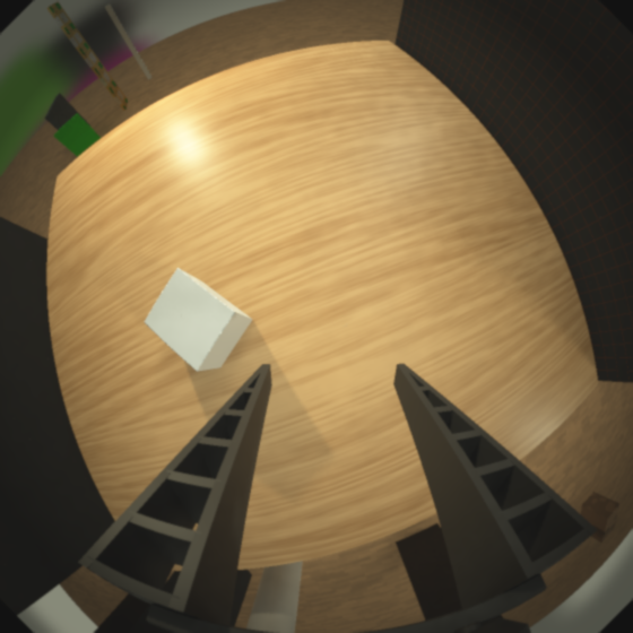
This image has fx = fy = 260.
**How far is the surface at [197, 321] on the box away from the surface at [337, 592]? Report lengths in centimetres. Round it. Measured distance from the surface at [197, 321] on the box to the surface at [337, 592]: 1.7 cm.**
That 1.7 cm doesn't fit this picture. I'd estimate 188 cm.

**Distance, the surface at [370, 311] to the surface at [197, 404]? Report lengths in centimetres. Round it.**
21 cm

